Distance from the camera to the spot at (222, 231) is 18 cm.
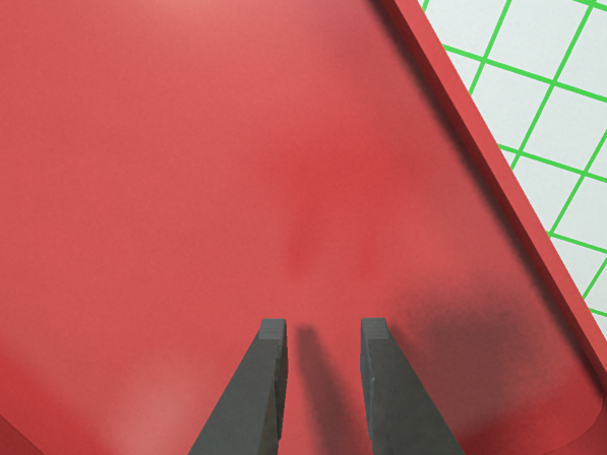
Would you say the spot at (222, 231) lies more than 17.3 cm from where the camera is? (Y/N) Y.
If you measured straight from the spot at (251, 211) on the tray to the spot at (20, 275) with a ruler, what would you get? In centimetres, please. Between the spot at (251, 211) on the tray and the spot at (20, 275), the distance is 10.6 cm.
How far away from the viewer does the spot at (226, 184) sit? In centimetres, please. The camera sees the spot at (226, 184) at a depth of 17.3 cm.
